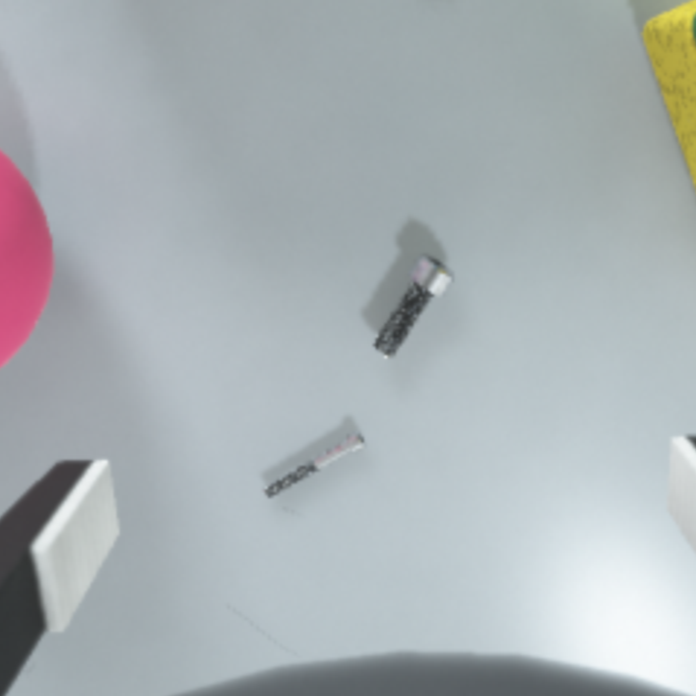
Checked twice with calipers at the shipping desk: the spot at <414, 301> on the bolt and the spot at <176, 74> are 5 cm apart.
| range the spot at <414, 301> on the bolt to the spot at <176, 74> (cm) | 5 |
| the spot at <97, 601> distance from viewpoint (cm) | 15 |
